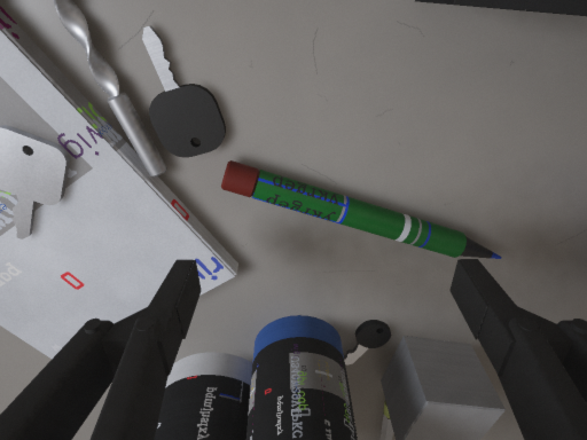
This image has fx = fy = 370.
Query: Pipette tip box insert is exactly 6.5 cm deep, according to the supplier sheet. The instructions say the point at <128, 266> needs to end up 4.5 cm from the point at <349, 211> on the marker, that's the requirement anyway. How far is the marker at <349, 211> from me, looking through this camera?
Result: 15.6 cm.
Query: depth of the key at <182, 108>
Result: 14 cm.
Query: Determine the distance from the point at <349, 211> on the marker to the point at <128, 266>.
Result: 10.3 cm.
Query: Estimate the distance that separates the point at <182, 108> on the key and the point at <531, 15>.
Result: 12.8 cm.
